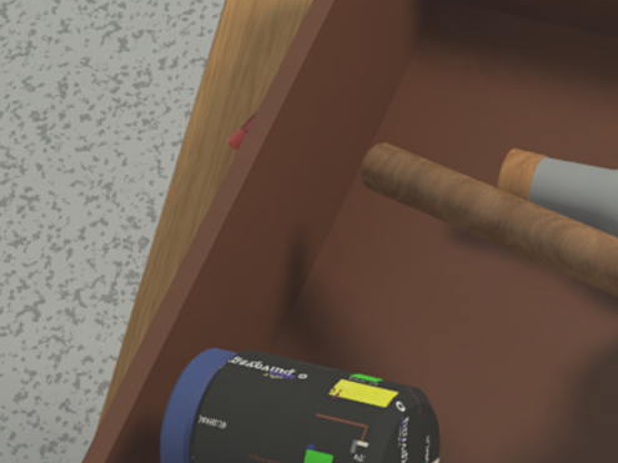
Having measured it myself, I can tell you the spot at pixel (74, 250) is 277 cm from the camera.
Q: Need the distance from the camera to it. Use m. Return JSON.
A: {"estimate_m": 2.77}
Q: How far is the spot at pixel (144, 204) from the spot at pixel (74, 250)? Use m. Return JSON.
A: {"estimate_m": 0.08}
